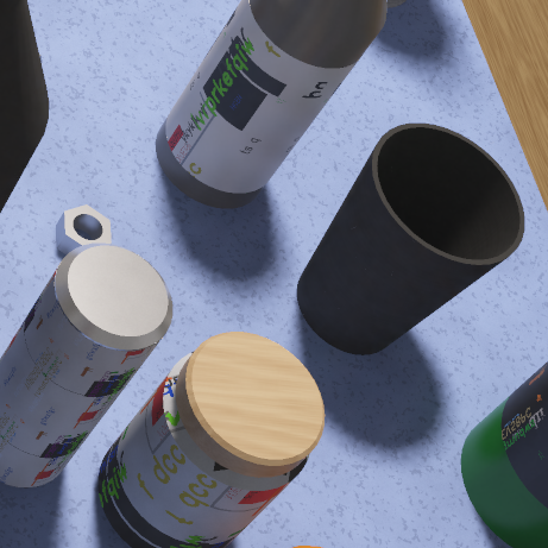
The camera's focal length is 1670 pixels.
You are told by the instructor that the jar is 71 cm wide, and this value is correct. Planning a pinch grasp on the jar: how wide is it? Roughly 71 millimeters. The 71 cm figure must have the wrong number or unit.
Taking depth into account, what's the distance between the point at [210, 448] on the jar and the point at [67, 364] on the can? 73 millimeters
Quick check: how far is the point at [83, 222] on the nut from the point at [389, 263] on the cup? 161 millimeters
